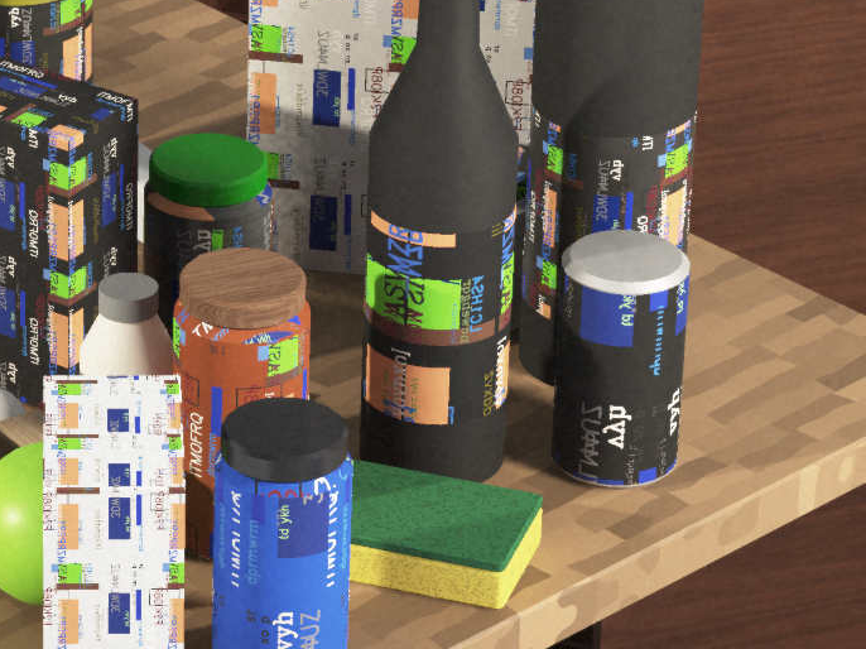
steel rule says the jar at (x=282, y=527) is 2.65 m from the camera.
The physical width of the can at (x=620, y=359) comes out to 0.08 m.
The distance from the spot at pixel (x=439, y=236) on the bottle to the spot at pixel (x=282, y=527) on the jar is 0.26 m.
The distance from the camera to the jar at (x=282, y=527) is 2.65 m.
